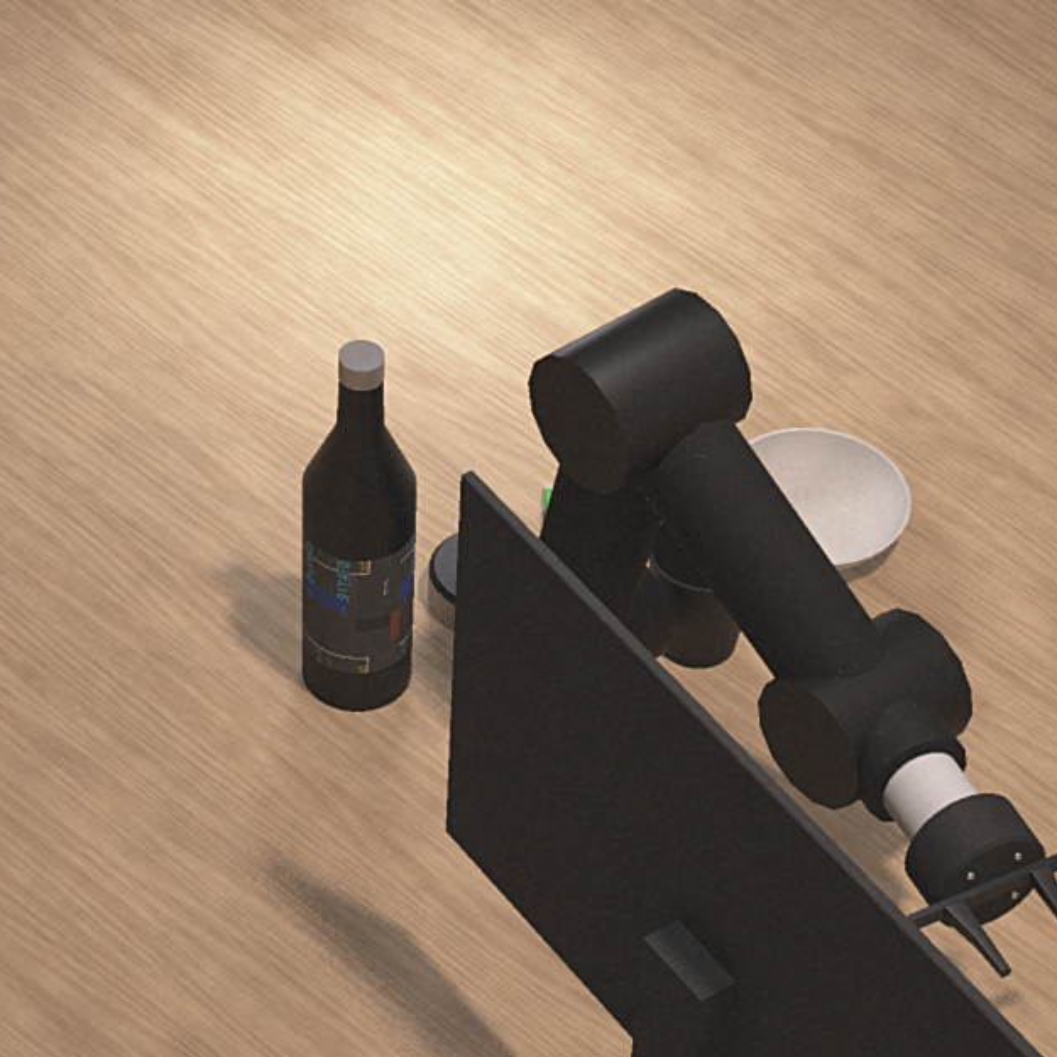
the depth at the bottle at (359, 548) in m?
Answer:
approx. 2.49 meters
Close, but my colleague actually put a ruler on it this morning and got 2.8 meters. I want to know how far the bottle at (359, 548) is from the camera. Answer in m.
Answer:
2.8 meters
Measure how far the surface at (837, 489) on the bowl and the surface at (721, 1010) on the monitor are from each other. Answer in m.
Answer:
approx. 0.83 meters
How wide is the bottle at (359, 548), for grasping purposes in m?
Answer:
approx. 0.08 meters
